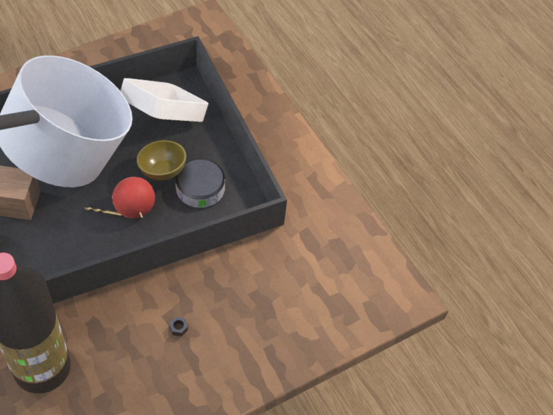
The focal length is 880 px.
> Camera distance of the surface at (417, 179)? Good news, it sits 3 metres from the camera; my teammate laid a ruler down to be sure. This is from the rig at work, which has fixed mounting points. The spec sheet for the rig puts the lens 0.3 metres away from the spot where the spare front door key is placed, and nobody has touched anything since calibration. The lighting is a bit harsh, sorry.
3 metres
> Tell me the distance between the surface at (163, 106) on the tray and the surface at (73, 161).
0.2 metres
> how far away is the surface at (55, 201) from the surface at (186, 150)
0.3 metres
